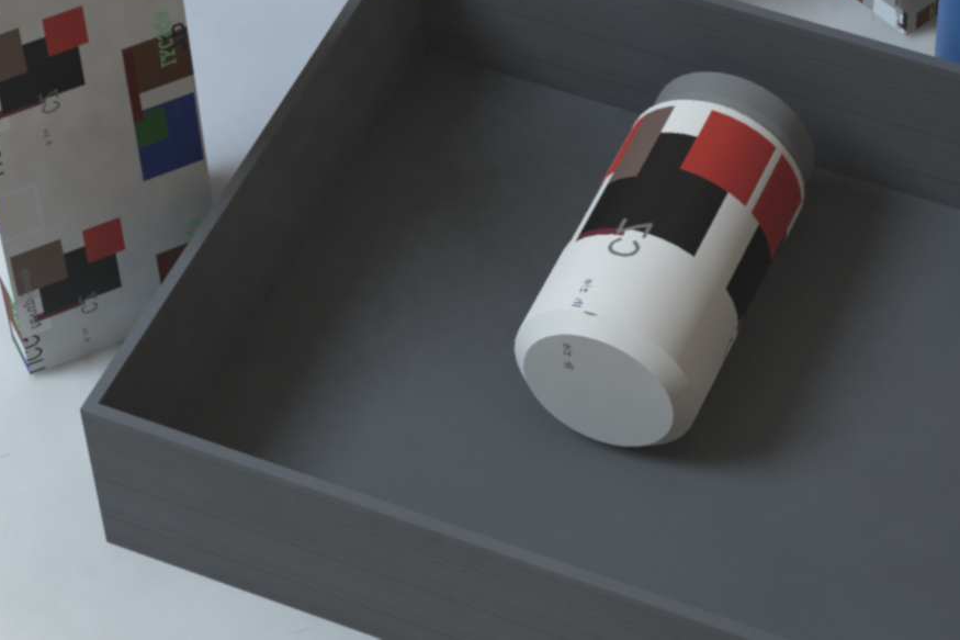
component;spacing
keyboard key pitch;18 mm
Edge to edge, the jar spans 67 mm.
